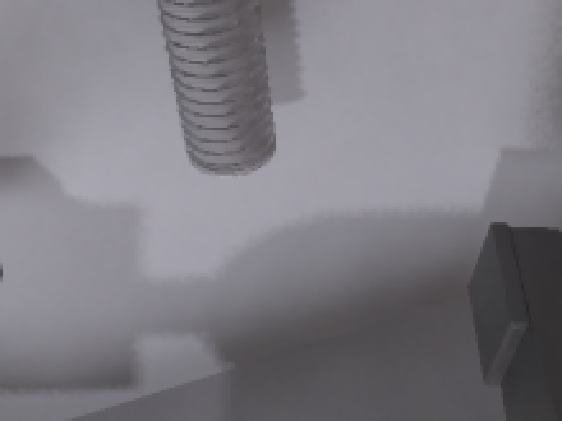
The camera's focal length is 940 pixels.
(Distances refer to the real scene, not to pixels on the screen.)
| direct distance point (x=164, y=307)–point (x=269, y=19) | 5.7cm |
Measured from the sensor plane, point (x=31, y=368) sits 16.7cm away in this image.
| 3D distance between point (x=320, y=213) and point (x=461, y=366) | 3.4cm |
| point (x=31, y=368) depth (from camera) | 16.7cm |
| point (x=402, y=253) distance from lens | 15.8cm |
